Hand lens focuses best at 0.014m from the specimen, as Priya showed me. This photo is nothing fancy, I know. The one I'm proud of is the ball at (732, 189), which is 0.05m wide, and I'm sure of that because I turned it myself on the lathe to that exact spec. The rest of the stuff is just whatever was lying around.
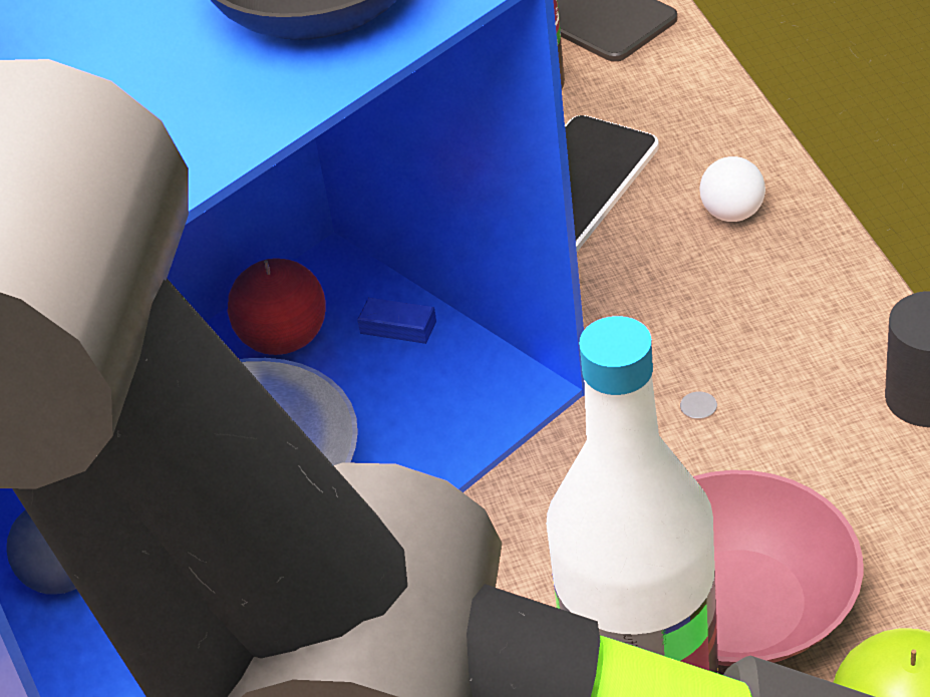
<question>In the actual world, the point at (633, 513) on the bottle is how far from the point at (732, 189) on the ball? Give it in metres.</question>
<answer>0.564m</answer>
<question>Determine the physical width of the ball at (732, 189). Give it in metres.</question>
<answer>0.05m</answer>
